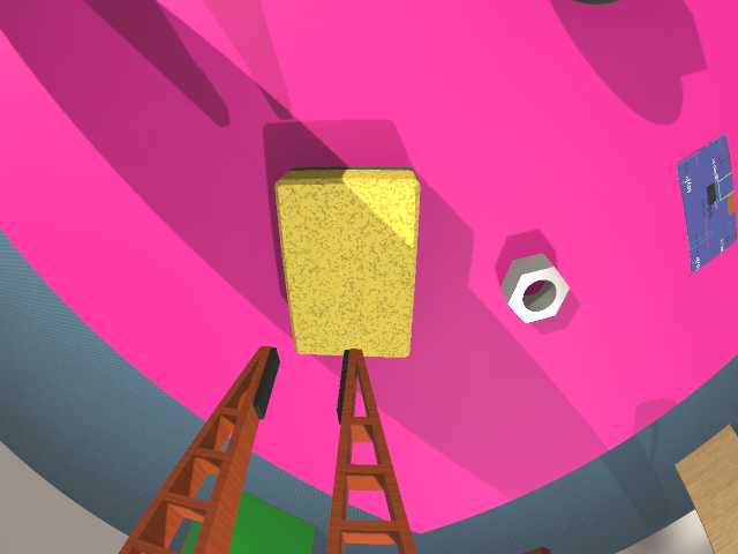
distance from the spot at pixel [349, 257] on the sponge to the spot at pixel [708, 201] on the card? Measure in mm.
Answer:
235 millimeters
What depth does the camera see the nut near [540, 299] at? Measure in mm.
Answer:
193 millimeters
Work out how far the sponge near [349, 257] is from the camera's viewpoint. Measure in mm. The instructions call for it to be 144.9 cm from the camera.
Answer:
163 millimeters
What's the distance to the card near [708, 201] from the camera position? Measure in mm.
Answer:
160 millimeters
